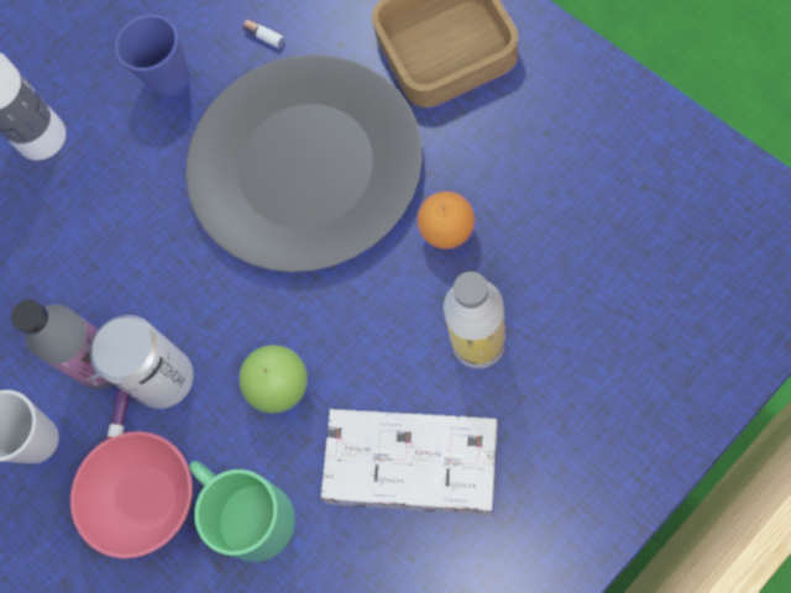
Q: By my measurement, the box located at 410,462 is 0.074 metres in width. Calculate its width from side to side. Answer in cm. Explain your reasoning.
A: Real span: about 7.4 cm (your figure)
No estimate is needed, so the answer is 7.4 cm.
